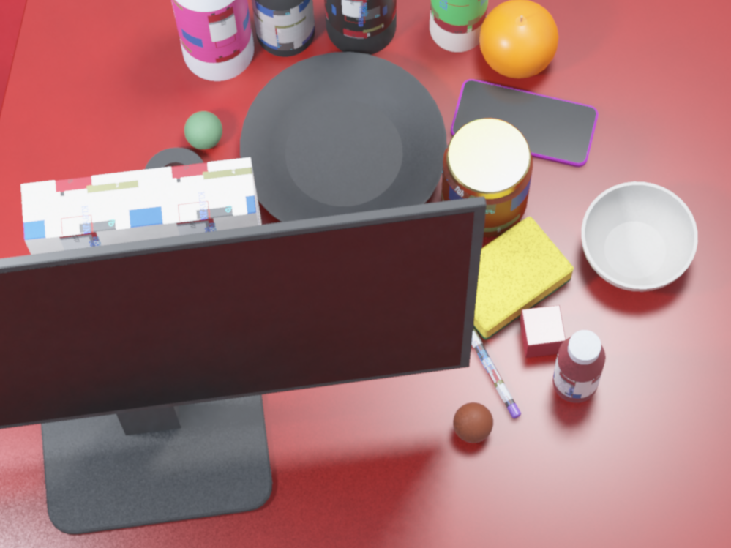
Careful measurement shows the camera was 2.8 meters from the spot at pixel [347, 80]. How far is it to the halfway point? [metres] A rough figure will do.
1.4 meters
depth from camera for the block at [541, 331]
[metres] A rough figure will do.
2.6 meters
